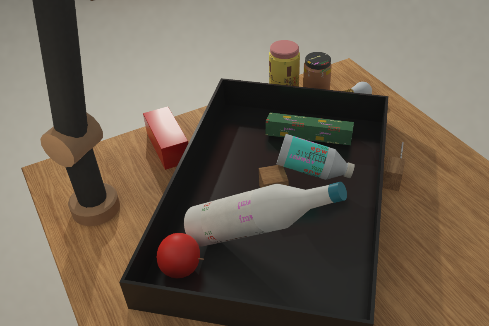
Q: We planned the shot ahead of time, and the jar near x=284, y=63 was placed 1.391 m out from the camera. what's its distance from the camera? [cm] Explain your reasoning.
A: Depth = 139.1 cm (as stated)
Answer: 139.1 cm
